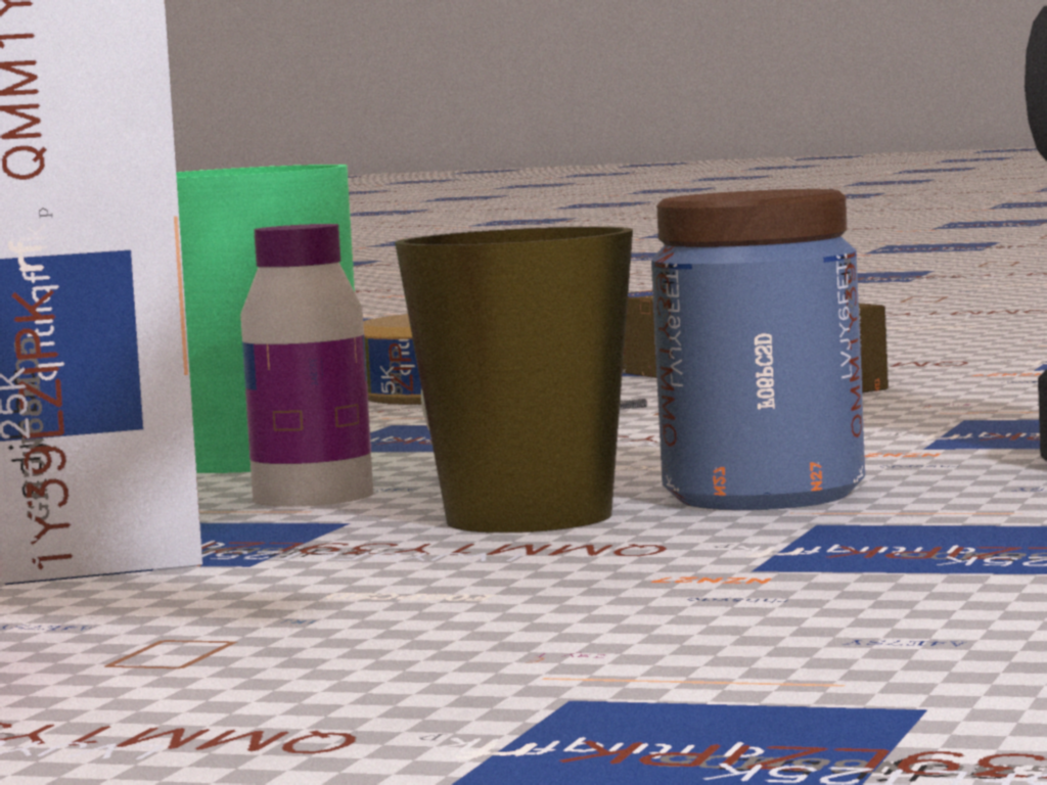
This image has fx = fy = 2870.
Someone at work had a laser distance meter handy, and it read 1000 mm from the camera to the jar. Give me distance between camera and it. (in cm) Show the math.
Depth ≈ 100.0 cm (given)
No estimate is needed, so the answer is 100.0 cm.
